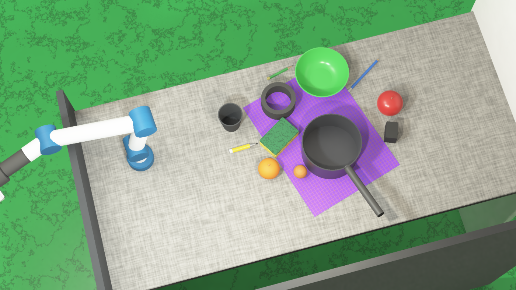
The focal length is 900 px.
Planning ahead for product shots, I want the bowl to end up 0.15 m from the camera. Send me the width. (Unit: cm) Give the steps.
Depth: about 265.0 cm
Opposite edges: (303, 90), (340, 54)
Span in pixels = sqrt((340 - 303)^2 + (90 - 54)^2) = 52 px
True span = depth * span in pixels / focal length = 265.0 * 52 / 900 = 15.3 cm
